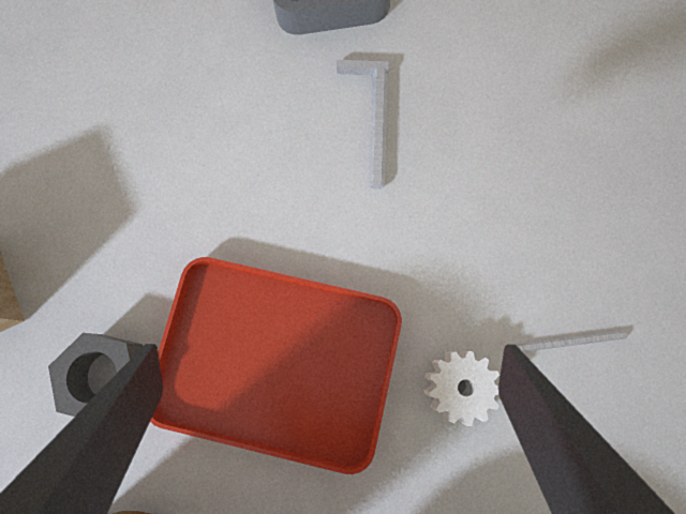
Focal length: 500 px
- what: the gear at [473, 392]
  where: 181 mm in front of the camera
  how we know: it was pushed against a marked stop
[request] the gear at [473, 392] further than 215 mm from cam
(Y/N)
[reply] N
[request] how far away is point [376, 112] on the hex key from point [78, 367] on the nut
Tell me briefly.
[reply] Straight line: 155 mm.
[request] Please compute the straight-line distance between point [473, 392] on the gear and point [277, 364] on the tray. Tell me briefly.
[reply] Straight line: 74 mm.
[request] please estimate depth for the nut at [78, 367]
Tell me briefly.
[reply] It's 188 mm away.
